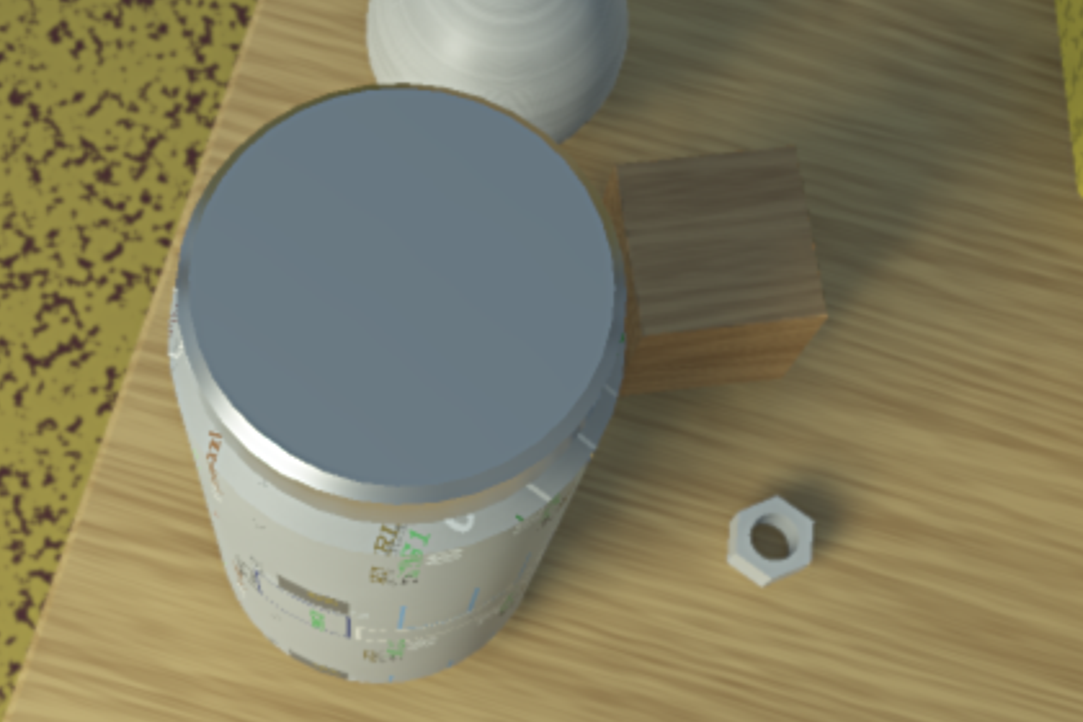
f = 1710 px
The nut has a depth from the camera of 37.2 cm.
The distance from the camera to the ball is 34.6 cm.
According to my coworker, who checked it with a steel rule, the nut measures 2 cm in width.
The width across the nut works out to 2 cm.
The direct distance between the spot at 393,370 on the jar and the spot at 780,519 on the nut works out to 16.6 cm.
